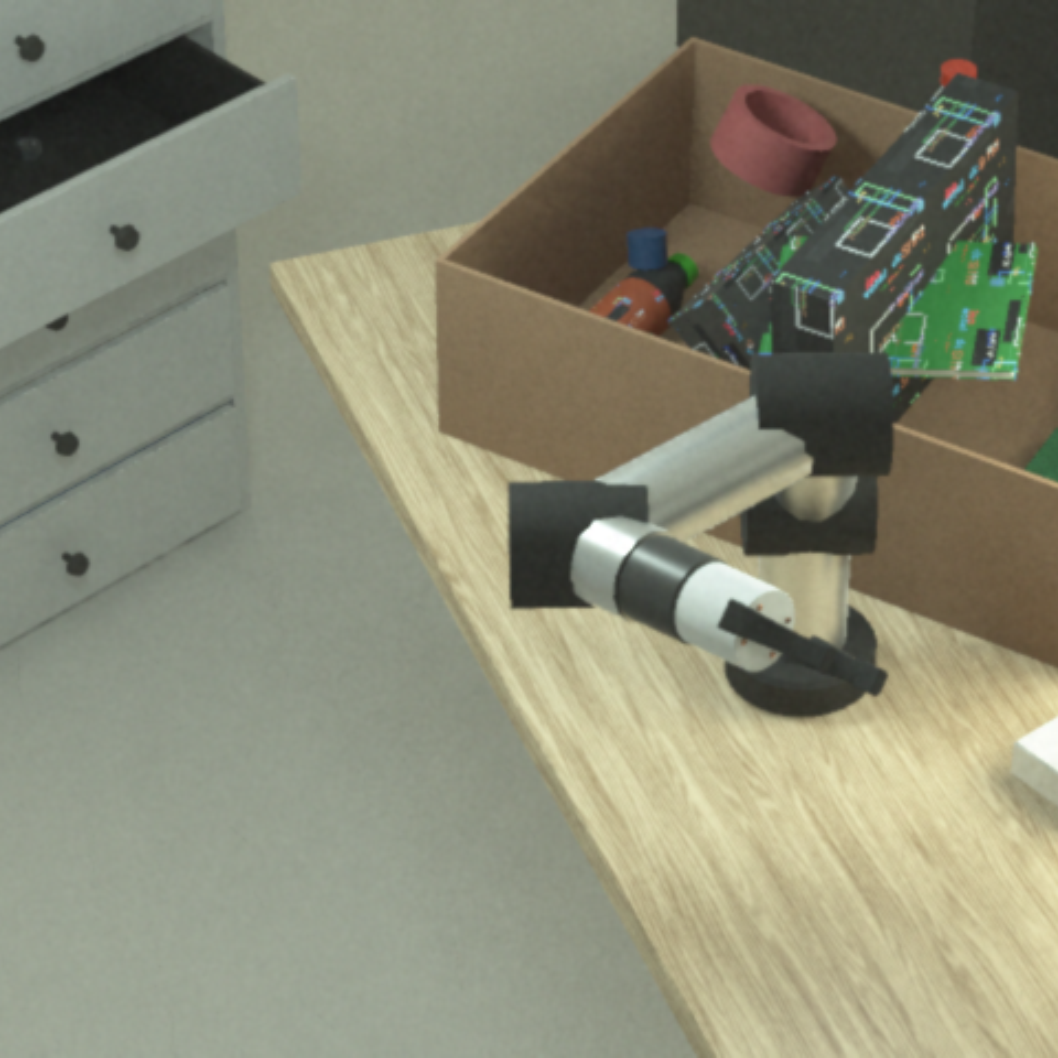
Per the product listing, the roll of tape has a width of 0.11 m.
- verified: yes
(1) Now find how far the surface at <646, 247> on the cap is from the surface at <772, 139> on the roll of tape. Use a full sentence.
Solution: Measured point to point, the surface at <772, 139> on the roll of tape and the surface at <646, 247> on the cap are 0.18 m apart.
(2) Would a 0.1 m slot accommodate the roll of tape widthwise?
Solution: No
